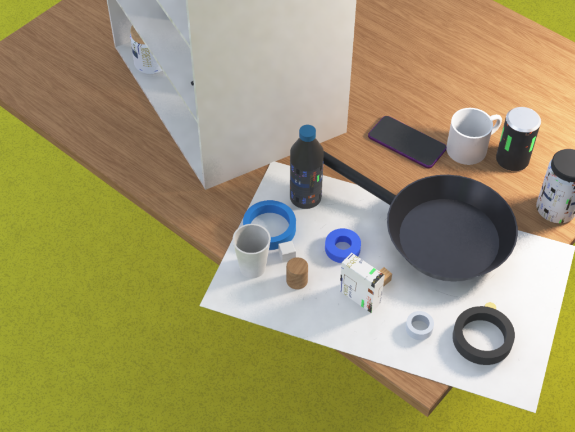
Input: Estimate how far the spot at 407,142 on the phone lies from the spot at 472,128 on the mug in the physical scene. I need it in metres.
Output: They're about 0.13 m apart.
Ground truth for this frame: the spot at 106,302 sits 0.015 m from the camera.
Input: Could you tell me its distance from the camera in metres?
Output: About 2.75 m, going by the photo. Is 0.015 m a typo?
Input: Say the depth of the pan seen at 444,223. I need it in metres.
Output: I'd say 1.92 m.
